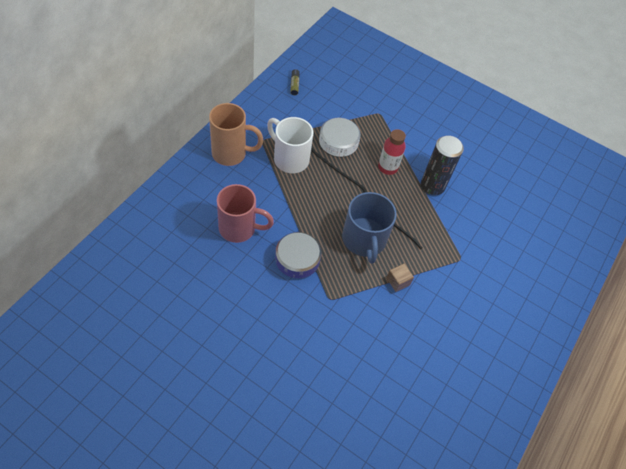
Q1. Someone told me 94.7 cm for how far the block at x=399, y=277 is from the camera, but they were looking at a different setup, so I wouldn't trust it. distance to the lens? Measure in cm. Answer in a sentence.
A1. I'd estimate 114.9 cm.

